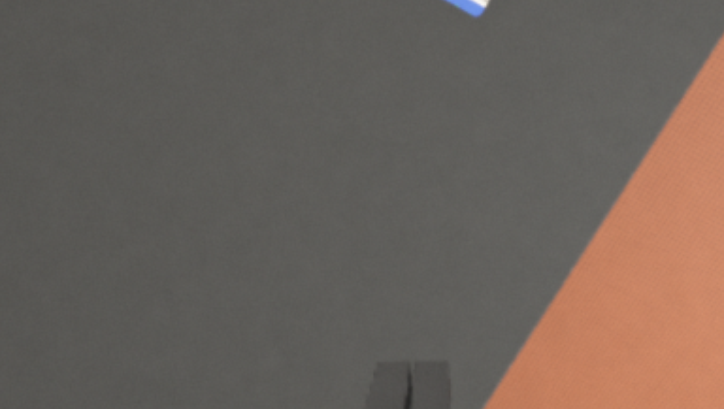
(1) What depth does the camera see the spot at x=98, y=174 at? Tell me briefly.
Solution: Close to 17.6 inches.
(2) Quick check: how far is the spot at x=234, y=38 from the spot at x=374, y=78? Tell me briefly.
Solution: Roughly 3 inches.
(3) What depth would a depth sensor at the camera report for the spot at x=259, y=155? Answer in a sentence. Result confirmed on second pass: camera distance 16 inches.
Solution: No need to estimate: it's 16 inches.
